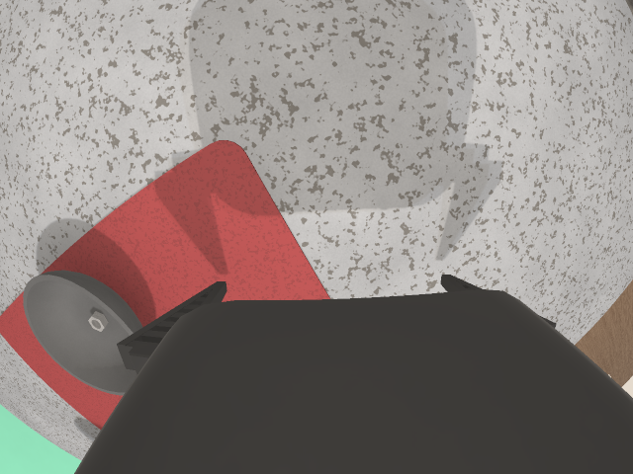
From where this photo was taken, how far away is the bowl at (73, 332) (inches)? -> Approximately 5.3 inches.
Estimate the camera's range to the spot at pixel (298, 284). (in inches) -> Approximately 5.3 inches.
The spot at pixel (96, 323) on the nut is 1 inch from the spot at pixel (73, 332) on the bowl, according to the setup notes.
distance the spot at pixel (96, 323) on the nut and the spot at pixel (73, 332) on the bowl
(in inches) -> 1 inch.
